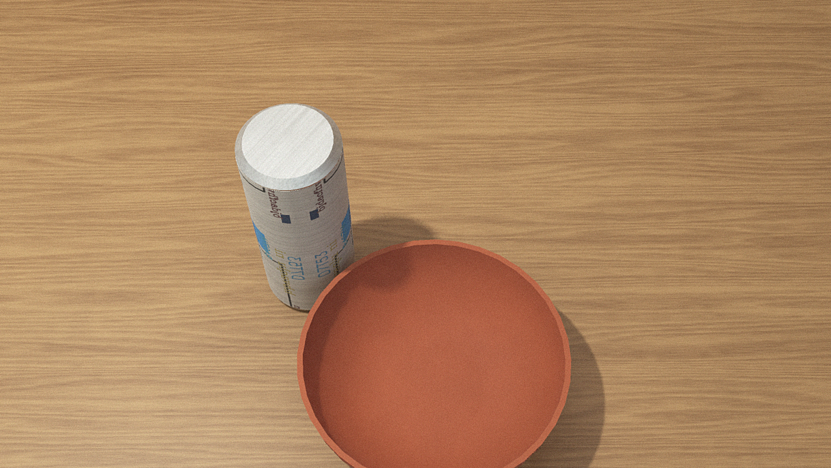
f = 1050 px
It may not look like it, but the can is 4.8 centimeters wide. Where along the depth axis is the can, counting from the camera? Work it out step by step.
Actual size = 4.8 cm (as stated)
Edges: (252, 218), (347, 193)
Size in the image = √((347 - 252)² + (218 - 193)²) = 98 px
Distance from the camera = focal length × actual size / size in the image = 1050 × 4.8 / 98 = 51.4 cm
